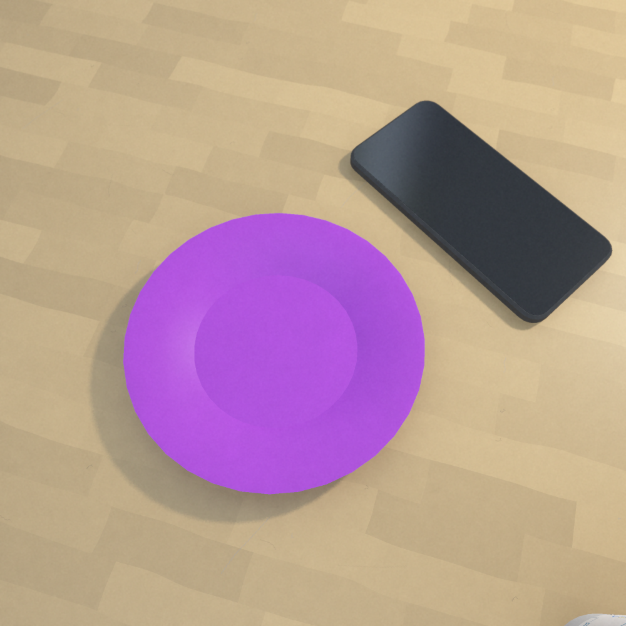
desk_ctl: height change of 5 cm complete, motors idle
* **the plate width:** 16 cm
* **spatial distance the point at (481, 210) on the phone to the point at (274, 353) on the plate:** 15 cm
